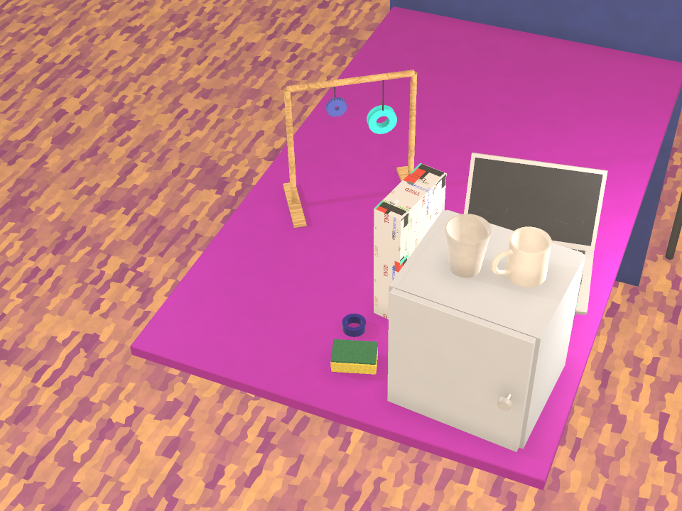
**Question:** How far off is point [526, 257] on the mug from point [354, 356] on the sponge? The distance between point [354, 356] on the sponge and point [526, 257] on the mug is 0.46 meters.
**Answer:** 0.46 meters

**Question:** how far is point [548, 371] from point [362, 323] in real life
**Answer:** approximately 0.42 meters

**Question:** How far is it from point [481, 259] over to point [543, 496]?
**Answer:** approximately 1.29 meters

